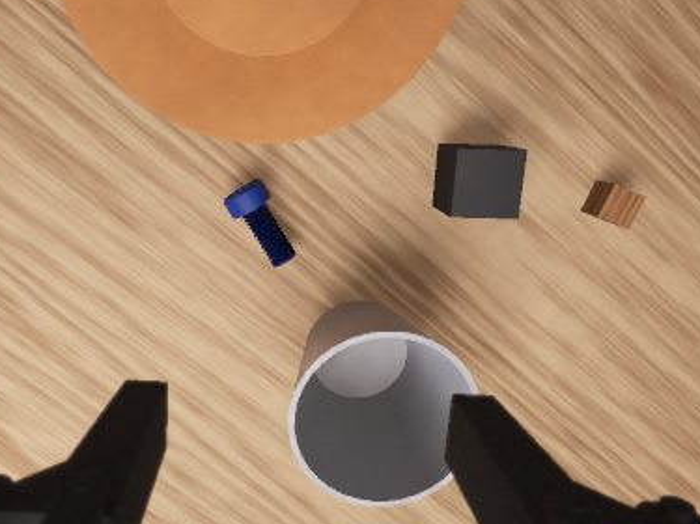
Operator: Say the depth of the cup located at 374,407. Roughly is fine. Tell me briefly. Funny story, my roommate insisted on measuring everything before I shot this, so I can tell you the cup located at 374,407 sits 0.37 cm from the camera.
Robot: It looks closer to 0.37 meters, so I'd double-check that 0.37 cm.
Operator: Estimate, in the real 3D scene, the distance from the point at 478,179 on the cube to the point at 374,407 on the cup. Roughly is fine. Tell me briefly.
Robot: My estimate is 0.15 meters.
